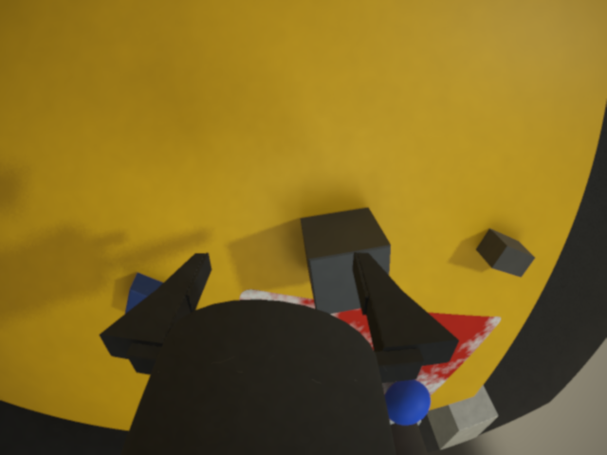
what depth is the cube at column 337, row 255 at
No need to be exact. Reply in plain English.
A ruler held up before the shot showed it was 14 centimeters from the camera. That's 14 centimeters.
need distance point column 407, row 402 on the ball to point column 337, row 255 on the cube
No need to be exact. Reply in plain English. Straight line: 20 centimeters.
